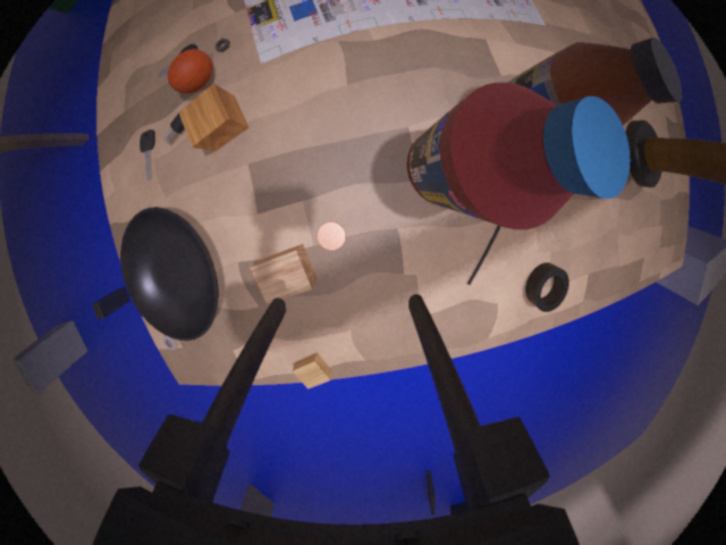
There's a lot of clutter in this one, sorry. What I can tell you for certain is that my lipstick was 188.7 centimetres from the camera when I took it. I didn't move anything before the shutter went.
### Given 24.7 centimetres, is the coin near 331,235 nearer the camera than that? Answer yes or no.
yes

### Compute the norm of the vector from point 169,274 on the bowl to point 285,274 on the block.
14.5 centimetres

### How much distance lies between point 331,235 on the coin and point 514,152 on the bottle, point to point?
15.9 centimetres

